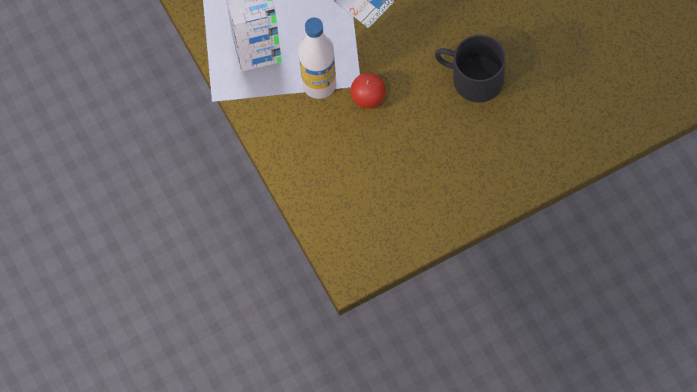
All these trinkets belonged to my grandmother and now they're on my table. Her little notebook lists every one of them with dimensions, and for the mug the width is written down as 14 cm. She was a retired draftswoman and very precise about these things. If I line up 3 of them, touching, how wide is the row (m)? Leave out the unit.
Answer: 0.42
